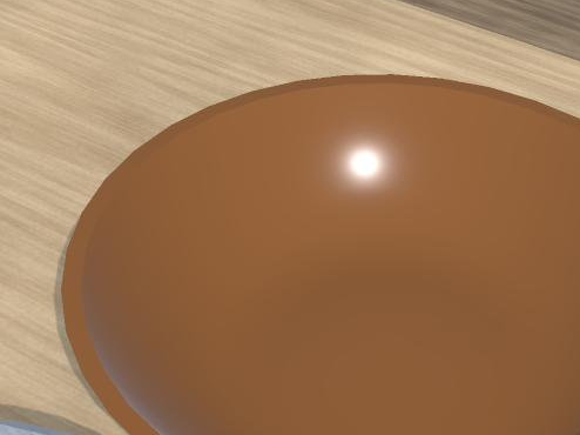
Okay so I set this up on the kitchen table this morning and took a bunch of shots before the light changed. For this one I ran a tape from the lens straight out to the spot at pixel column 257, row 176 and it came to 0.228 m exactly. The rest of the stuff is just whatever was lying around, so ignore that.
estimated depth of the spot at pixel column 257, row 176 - 0.228 m
